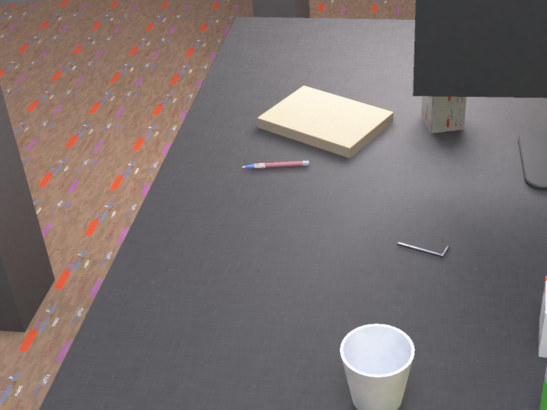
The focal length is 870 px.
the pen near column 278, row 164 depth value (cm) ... 144.1
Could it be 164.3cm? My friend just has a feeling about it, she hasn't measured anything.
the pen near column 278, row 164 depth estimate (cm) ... 144.1
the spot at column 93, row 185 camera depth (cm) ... 274.6
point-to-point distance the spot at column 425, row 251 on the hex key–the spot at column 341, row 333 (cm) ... 20.1
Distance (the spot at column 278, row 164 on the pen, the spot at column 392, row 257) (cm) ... 29.6
